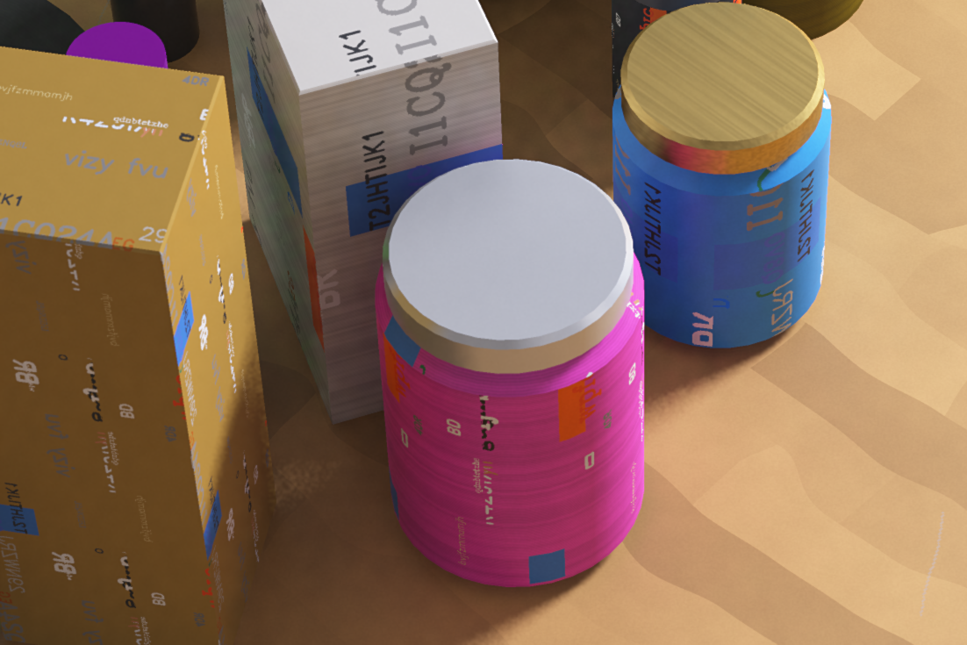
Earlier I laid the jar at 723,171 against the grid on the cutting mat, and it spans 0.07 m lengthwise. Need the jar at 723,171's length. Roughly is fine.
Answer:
0.07 m
